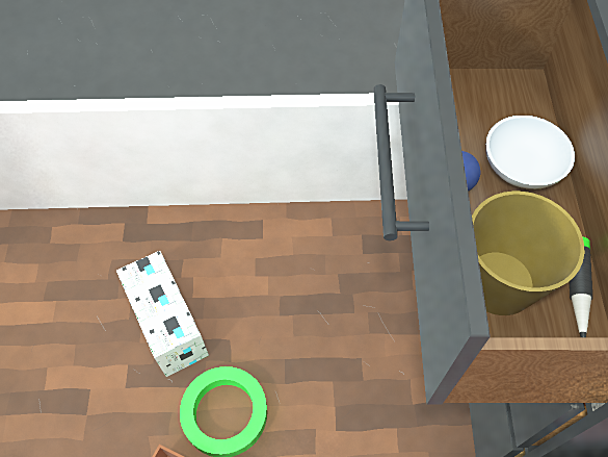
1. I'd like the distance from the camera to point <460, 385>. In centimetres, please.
about 45.4 centimetres
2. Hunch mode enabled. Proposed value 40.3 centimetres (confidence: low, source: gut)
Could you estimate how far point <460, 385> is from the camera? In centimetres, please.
about 45.4 centimetres
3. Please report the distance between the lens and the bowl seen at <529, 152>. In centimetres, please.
about 60.9 centimetres
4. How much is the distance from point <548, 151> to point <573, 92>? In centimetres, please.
about 6 centimetres
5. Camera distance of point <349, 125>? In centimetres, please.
about 83.3 centimetres
